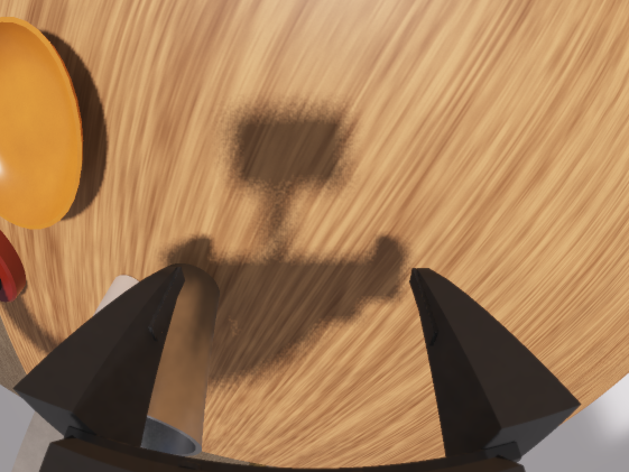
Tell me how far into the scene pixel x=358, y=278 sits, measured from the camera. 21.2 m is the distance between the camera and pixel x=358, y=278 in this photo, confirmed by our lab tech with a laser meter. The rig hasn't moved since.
Roughly 21.2 cm. The 21.2 m figure must have the wrong number or unit.
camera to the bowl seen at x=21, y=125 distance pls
The bowl seen at x=21, y=125 sits about 13.9 cm away.
